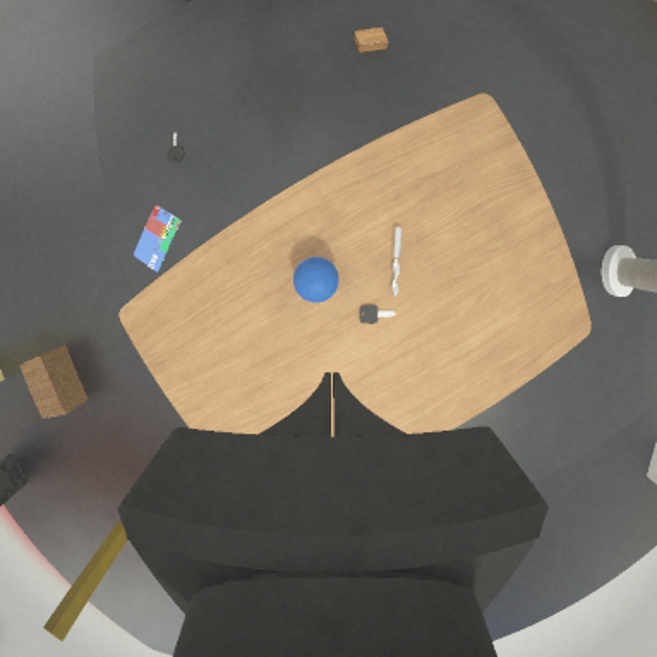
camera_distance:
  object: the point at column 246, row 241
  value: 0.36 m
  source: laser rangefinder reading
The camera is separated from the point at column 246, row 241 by 0.36 m.
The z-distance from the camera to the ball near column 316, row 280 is 0.318 m.
